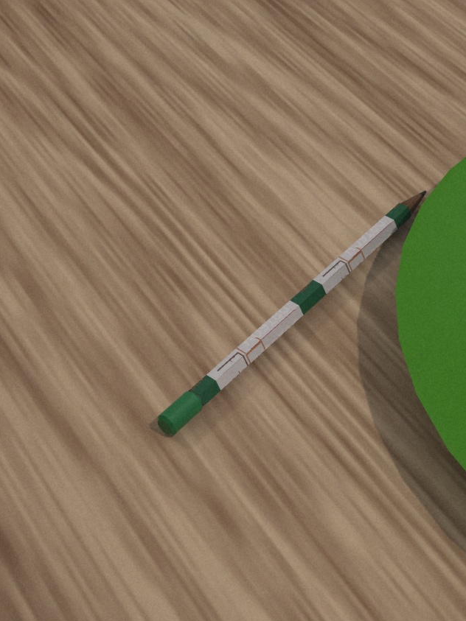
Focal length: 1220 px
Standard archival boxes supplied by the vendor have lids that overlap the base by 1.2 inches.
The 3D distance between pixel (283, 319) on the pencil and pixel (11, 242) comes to 4 inches.
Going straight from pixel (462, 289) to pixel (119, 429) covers 4 inches.
